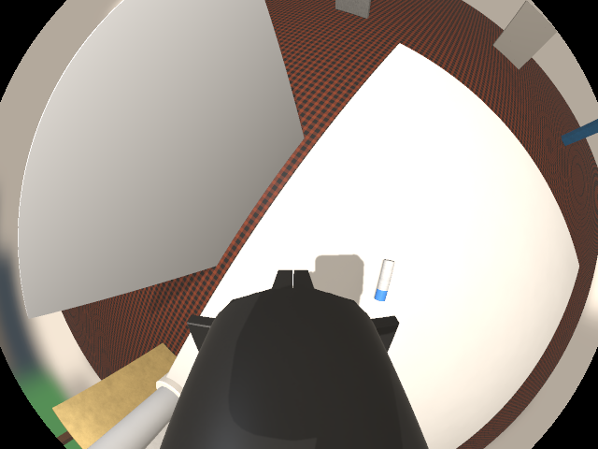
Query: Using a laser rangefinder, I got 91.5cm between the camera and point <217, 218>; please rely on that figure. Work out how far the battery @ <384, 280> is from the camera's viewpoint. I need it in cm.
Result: Approx. 23.2cm.
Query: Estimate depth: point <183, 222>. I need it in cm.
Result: Approx. 68.6cm.
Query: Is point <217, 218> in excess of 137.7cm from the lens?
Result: No.
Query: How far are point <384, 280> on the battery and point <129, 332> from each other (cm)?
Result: Approx. 257.2cm.
